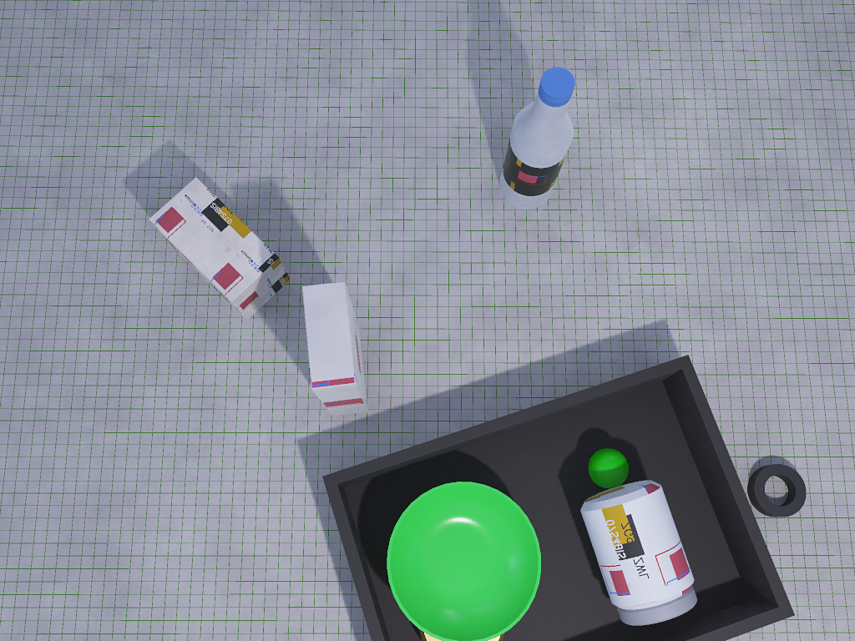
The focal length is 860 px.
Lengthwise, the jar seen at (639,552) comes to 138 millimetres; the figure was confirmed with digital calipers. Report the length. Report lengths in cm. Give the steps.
Physical span: about 13.8 cm (as stated)
There's nothing to calculate: the length is 13.8 cm.
